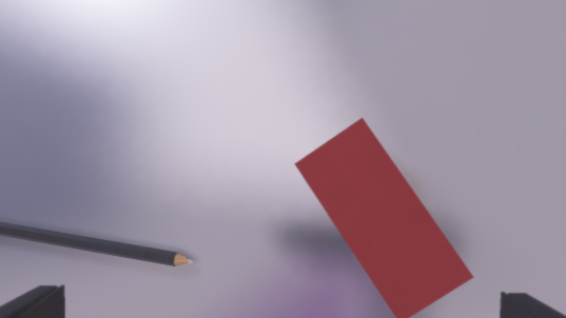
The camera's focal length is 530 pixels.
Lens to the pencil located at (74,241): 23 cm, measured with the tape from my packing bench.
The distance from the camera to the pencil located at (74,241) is 23 cm.
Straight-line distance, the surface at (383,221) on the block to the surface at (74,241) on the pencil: 13.8 cm.
